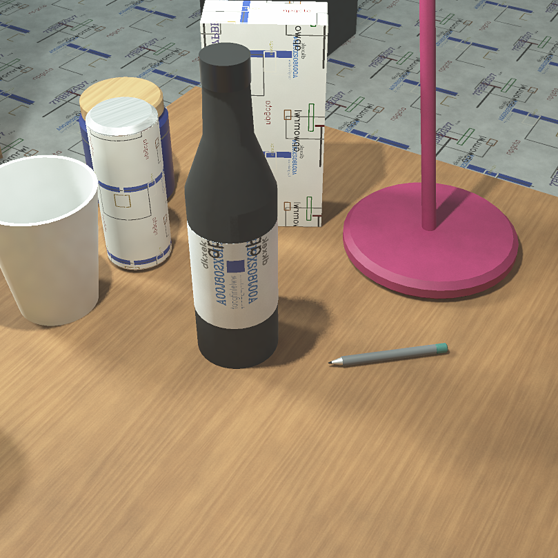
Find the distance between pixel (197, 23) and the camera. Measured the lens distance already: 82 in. 82 in
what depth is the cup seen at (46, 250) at 18 in
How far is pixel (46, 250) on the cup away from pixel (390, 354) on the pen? 8 in
